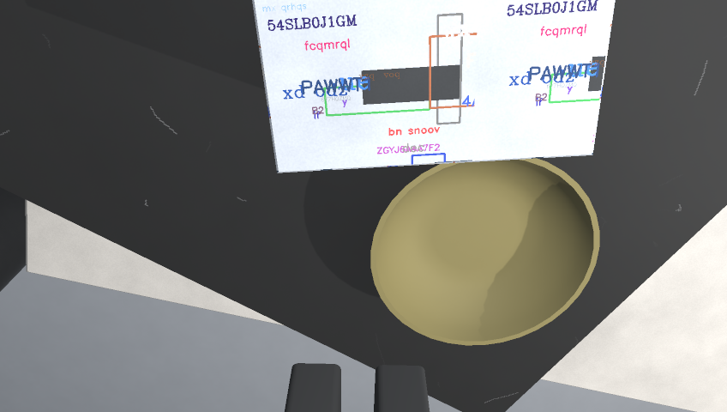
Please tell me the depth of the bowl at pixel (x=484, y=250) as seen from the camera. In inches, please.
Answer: The range from the camera to the bowl at pixel (x=484, y=250) is 12.5 inches.
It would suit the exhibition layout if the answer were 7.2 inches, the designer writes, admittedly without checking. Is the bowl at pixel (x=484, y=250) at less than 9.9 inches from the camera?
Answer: No
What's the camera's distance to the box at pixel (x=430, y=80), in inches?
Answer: The distance from the camera to the box at pixel (x=430, y=80) is 7.3 inches.
